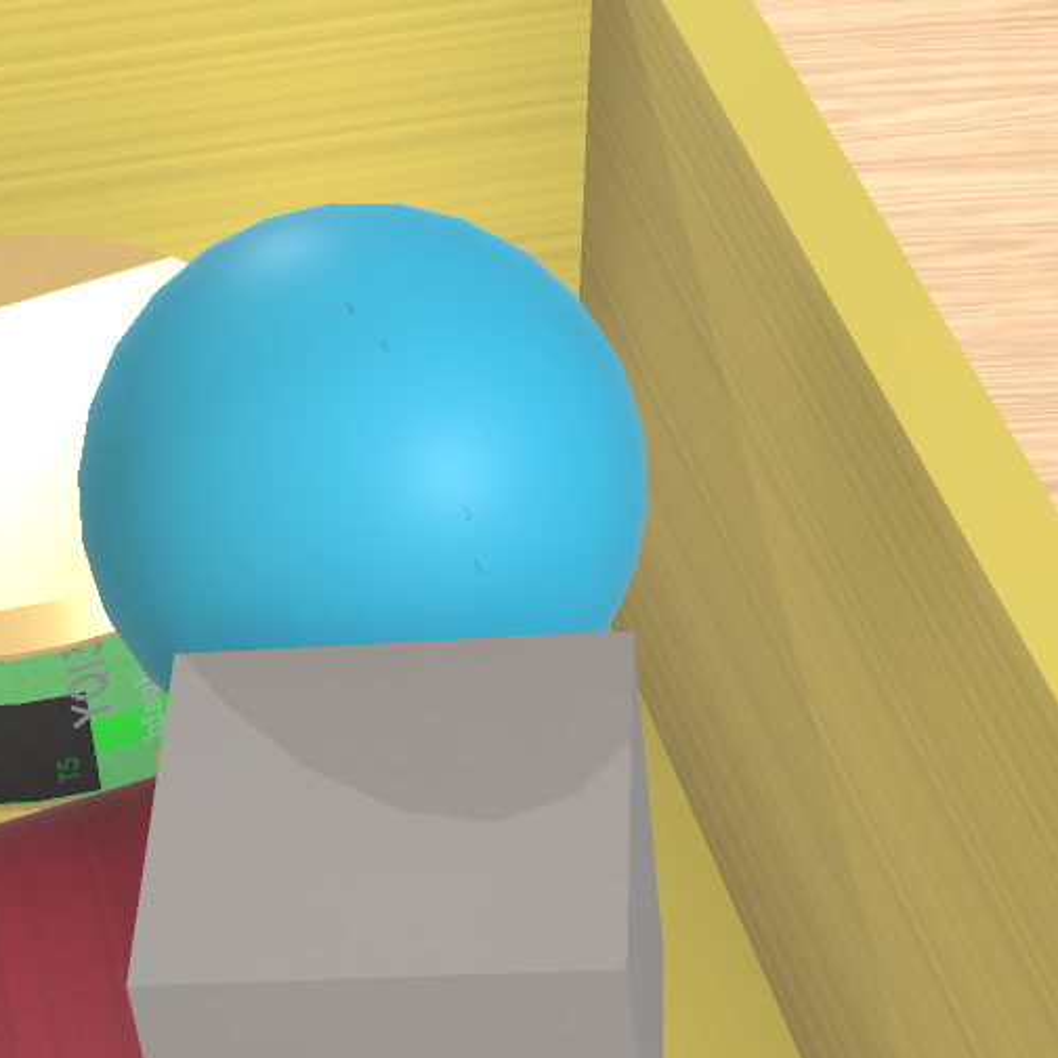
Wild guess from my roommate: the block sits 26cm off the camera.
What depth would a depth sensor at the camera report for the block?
38.3cm.
